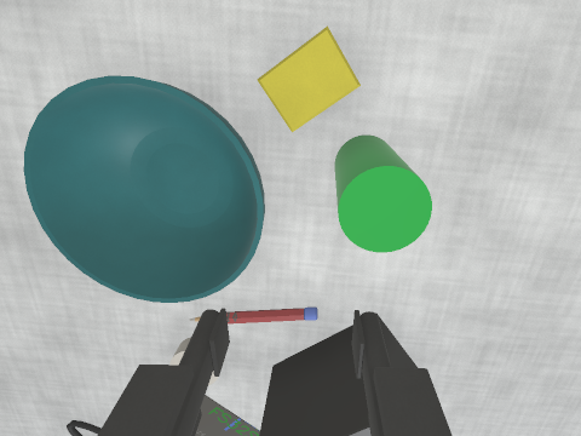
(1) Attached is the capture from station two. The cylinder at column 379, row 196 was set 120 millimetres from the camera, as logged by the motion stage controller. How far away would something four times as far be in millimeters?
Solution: 480 millimetres.
